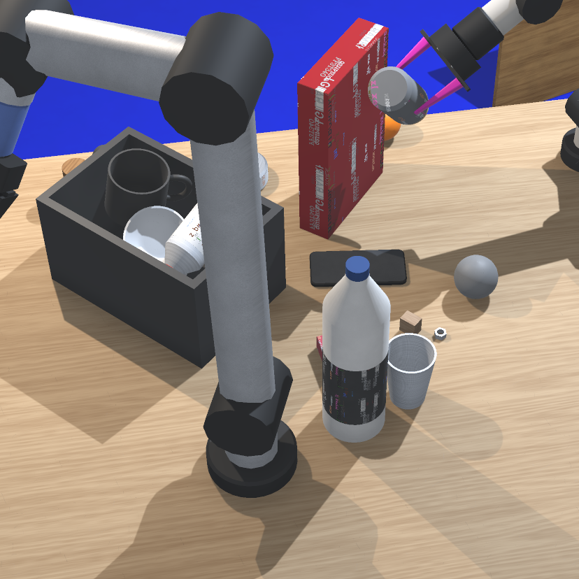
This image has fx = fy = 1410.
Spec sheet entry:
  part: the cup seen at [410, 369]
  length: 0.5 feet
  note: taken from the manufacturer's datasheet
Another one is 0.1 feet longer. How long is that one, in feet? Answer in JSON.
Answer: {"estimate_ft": 0.6}
